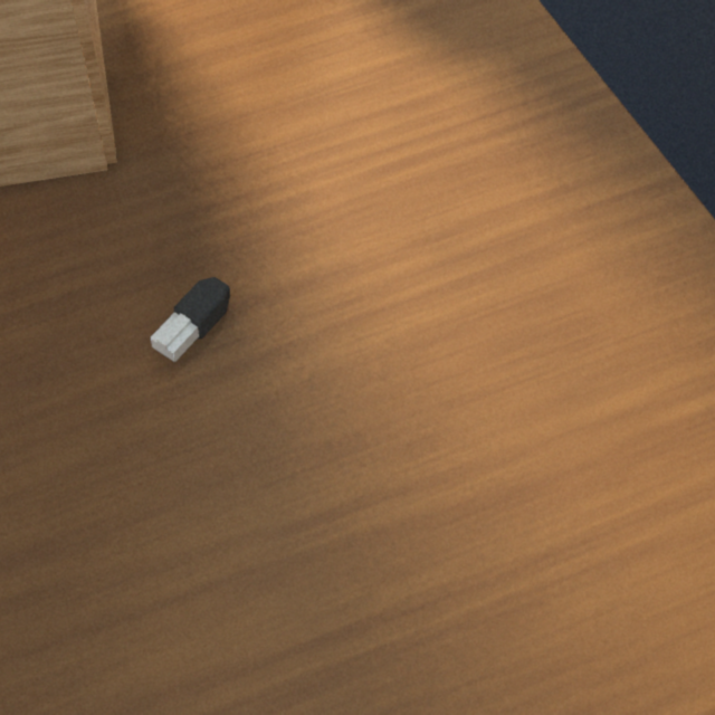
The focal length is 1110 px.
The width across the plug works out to 16 mm.
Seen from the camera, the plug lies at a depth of 425 mm.
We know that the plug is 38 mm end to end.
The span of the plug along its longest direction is 38 mm.
